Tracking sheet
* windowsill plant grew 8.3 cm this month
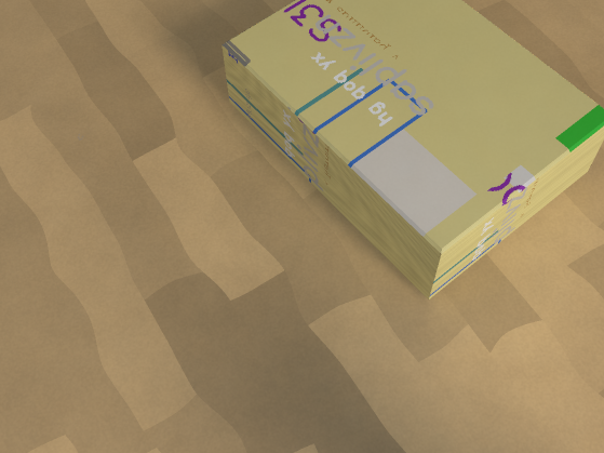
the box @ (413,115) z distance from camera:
22.3 cm
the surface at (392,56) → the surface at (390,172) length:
4 cm
